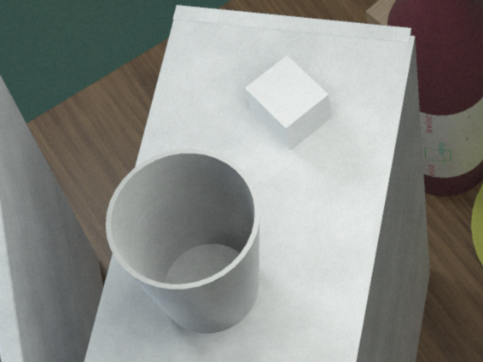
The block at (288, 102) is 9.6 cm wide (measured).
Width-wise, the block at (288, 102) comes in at 9.6 cm.
